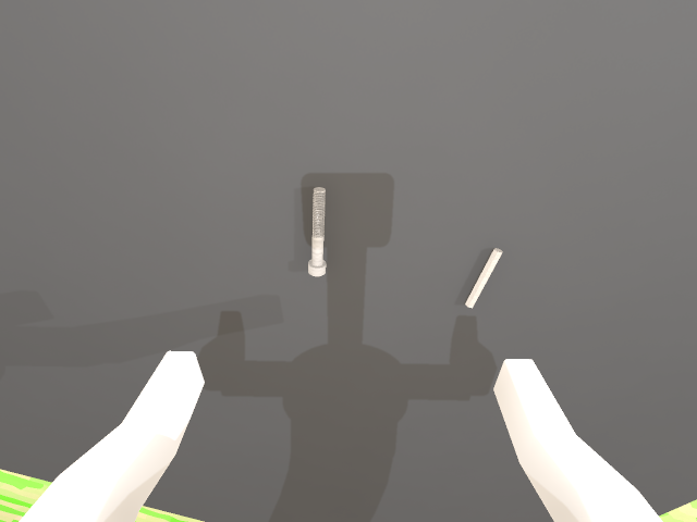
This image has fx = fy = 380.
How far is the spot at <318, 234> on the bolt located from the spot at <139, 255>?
3.2 in
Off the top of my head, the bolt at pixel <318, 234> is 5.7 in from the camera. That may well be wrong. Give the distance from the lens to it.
6.1 in
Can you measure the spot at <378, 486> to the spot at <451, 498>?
2.3 in
